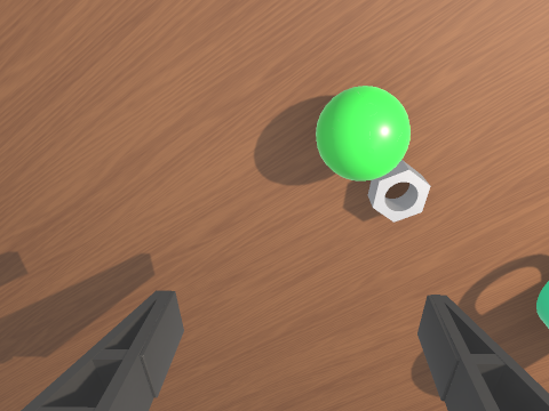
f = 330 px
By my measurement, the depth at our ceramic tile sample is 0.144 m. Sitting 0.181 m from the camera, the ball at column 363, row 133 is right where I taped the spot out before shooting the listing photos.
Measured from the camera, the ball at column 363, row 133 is 0.181 m away.
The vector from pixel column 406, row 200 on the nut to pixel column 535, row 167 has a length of 0.106 m.
